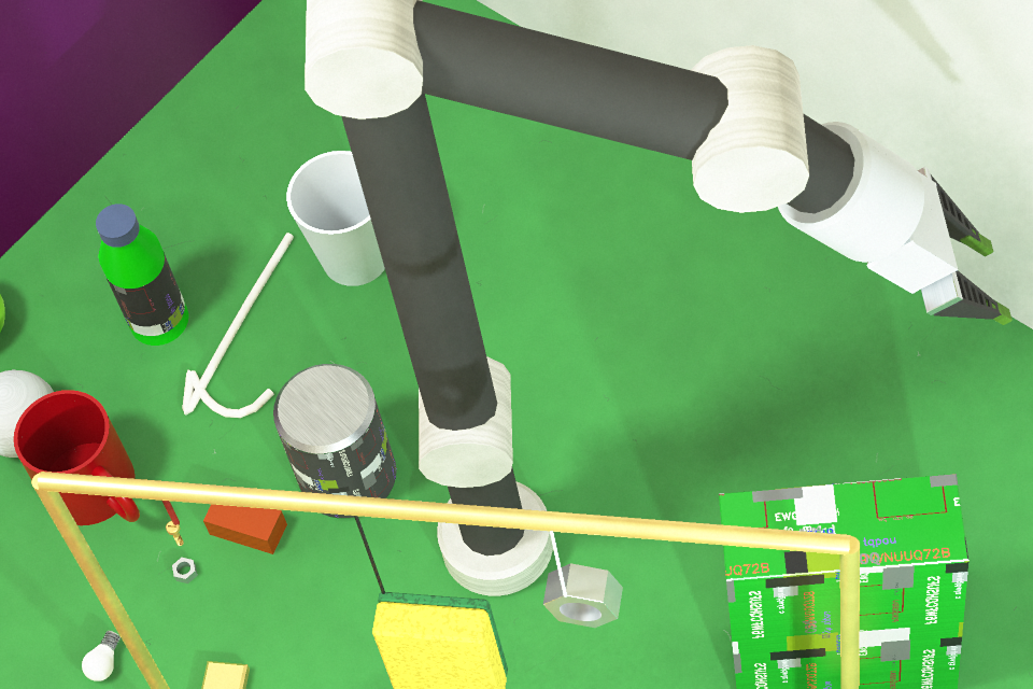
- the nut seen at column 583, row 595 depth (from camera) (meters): 1.49
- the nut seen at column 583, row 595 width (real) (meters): 0.04
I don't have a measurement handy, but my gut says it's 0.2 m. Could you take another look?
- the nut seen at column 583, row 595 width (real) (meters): 0.04
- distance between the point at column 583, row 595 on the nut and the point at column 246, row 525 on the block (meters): 0.48
